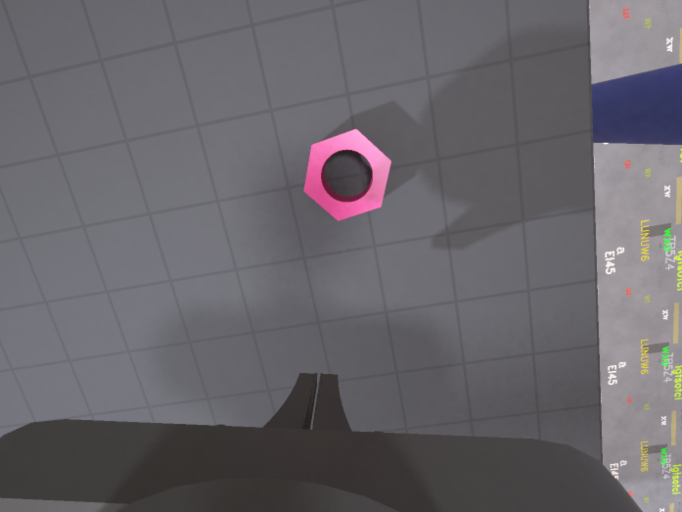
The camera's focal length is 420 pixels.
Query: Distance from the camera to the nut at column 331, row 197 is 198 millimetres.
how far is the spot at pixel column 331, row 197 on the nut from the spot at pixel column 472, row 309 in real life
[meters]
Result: around 0.102m
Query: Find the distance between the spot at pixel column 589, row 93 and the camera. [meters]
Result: around 0.198m
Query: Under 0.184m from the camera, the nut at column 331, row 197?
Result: no
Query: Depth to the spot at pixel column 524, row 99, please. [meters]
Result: around 0.2m
